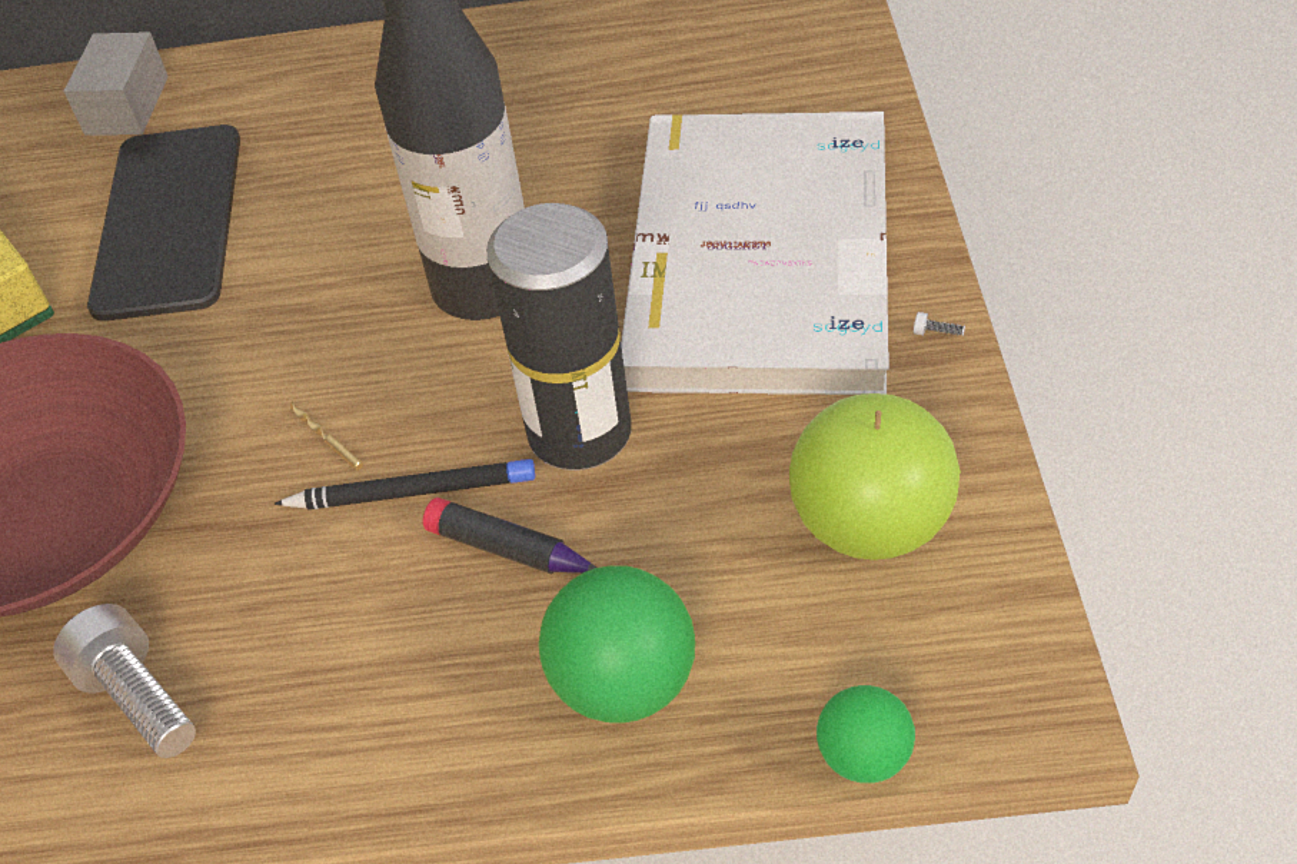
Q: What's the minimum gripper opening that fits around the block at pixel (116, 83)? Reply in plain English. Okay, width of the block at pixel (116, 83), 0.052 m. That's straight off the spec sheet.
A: Based on your figure, 0.052 m.
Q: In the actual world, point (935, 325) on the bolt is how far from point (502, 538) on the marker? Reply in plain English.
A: 0.211 m
